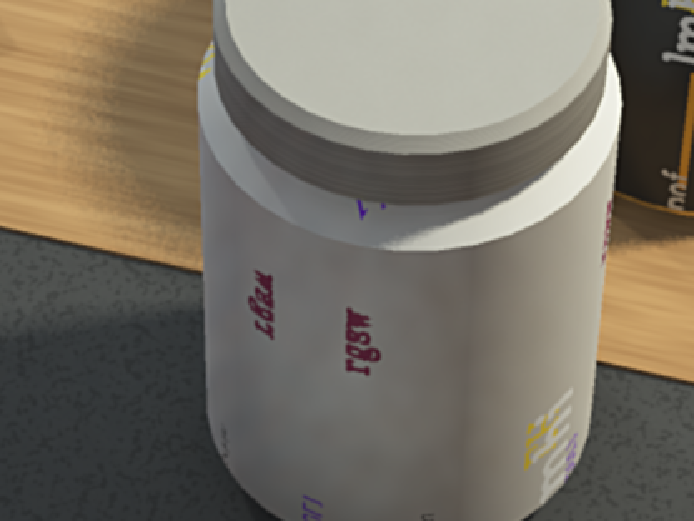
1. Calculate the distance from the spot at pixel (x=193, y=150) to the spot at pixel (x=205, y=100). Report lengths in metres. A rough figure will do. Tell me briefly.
Straight line: 0.11 m.
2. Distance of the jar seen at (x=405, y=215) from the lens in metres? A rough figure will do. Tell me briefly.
Its depth is about 0.52 m.
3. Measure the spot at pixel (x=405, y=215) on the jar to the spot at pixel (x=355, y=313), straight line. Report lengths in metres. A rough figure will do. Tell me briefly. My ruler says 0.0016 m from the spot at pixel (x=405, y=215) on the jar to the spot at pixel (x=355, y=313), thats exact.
Roughly 0.02 m. The 0.0016 m figure must have the wrong number or unit.
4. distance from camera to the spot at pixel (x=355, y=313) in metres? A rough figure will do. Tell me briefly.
The spot at pixel (x=355, y=313) sits about 0.53 m away.
